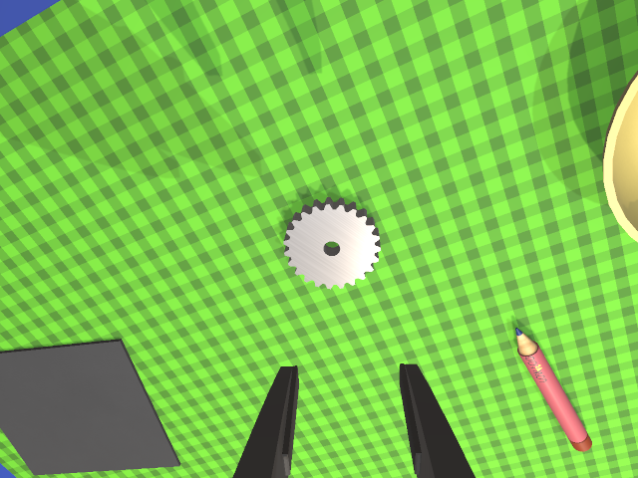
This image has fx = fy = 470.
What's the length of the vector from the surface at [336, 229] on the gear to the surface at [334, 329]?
6.3 cm
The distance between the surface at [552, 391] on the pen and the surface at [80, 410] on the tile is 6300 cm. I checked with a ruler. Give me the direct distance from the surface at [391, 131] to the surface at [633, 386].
19.4 cm
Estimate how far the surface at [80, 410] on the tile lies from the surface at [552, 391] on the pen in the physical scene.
I think there's been a mix-up: it looks like 27 cm, not 6300 cm.
